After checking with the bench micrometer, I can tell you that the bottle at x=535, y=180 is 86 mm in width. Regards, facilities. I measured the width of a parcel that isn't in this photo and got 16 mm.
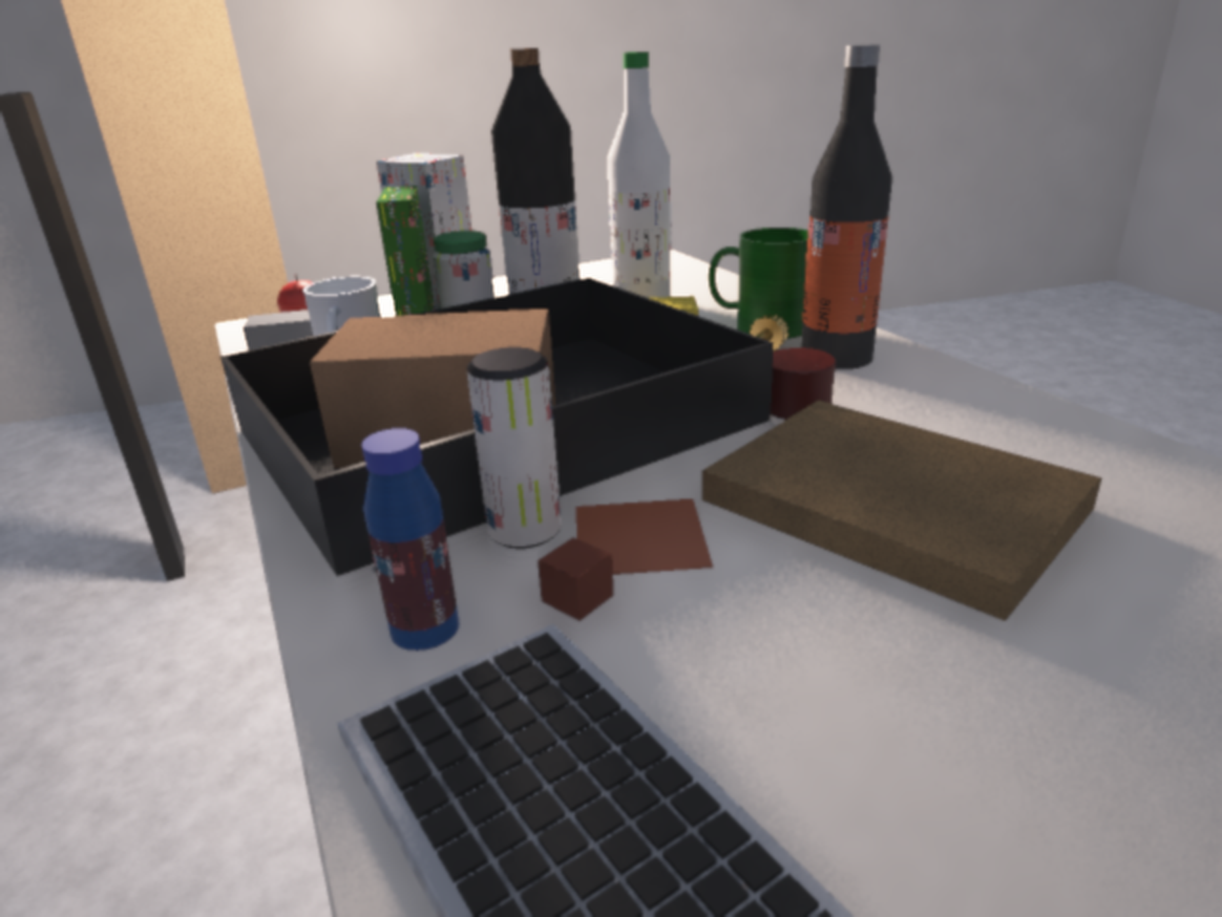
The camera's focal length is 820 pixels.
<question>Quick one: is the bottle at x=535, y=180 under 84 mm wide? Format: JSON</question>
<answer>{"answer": false}</answer>
